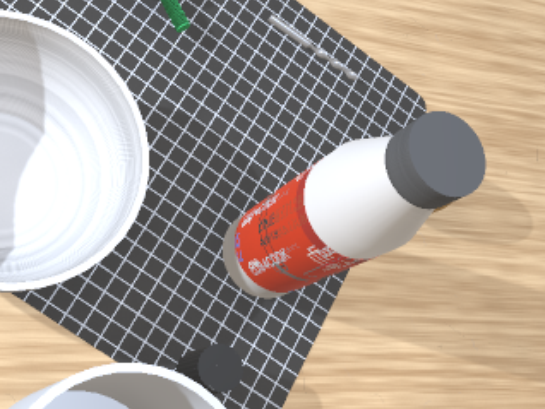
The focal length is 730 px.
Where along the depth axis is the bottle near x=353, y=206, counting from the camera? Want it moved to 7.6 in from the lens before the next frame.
10.6 in.
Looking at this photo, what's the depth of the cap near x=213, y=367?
12 in.
